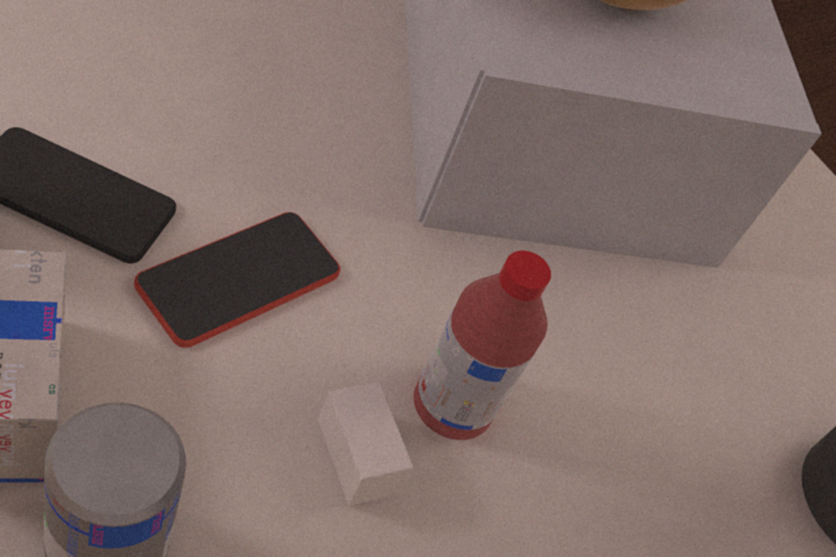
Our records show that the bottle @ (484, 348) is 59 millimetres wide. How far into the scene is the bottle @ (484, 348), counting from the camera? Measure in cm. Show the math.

Real span ≈ 5.9 cm (as stated)
Endpoints: (448, 320), (525, 367)
Span in pixels = √((525 − 448)² + (367 − 320)²) = 90 px
Focal length ≈ 1110 px
Distance from the camera = focal length × real span / span in pixels = 1110 × 5.9 / 90 = 72.8 cm
